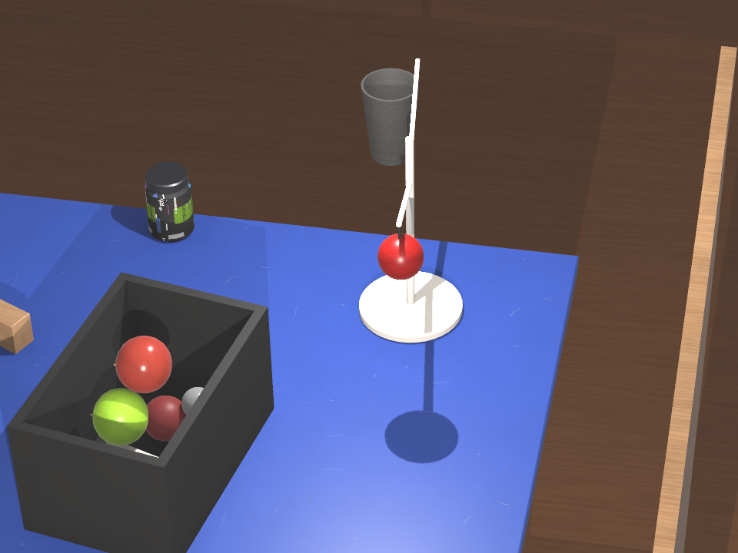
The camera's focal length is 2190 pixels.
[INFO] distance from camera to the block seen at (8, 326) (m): 2.87
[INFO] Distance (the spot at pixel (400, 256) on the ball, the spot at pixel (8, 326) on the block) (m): 0.57
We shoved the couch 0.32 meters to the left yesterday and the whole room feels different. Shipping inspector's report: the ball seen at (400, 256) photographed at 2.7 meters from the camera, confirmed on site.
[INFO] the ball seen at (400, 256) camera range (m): 2.7
